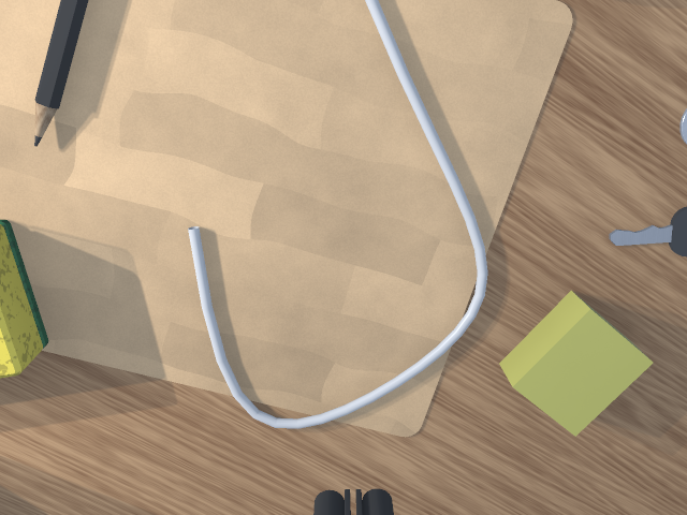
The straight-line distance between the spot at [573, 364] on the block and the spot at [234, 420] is 174 millimetres.
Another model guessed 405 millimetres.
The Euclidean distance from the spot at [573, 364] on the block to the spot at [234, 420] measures 174 millimetres.
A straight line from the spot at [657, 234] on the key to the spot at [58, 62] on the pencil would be 285 millimetres long.
